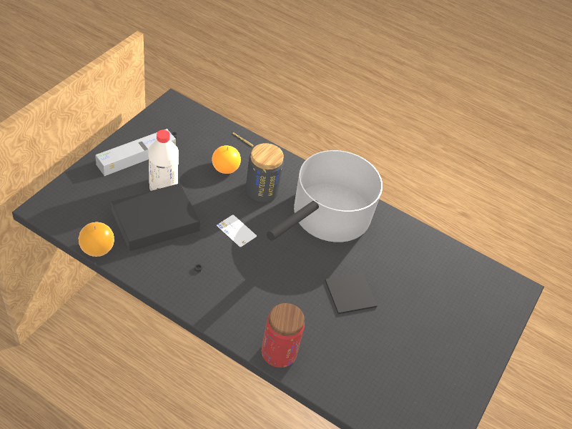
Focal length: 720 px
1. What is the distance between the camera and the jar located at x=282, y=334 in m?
1.4 m
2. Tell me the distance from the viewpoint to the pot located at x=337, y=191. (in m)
1.84 m
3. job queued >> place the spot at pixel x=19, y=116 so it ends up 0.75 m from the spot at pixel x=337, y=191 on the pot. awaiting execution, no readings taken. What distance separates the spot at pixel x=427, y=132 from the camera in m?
3.09 m
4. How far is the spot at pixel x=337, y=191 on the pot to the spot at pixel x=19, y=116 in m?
0.79 m
